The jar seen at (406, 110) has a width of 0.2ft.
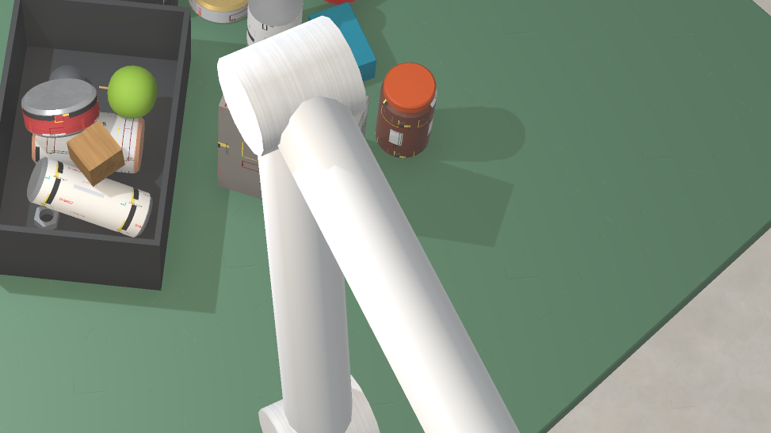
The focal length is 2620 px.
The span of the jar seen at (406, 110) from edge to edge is 0.2ft.
